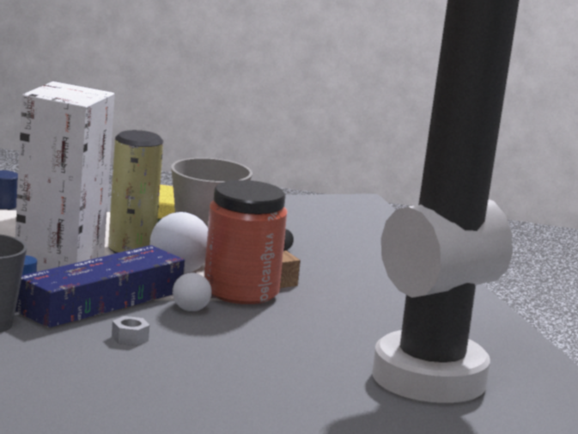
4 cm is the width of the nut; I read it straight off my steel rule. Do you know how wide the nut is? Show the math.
Real span = 4.0 cm, as given
Answer: 4.0 cm
